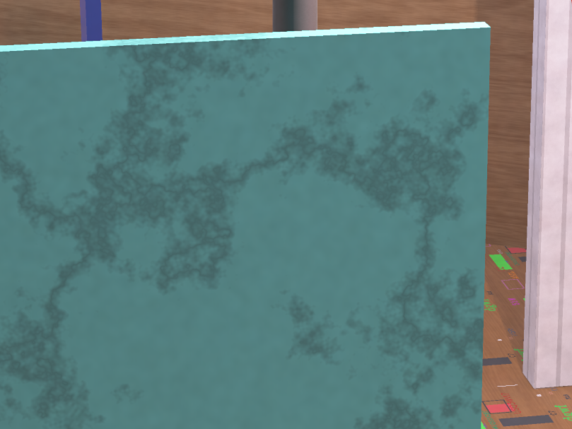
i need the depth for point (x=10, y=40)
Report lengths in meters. ~5.41 m
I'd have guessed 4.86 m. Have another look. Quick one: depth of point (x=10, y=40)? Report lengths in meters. ~5.41 m
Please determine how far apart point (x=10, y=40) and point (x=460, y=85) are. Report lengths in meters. ~3.91 m
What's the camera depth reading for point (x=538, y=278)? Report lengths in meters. ~4.06 m
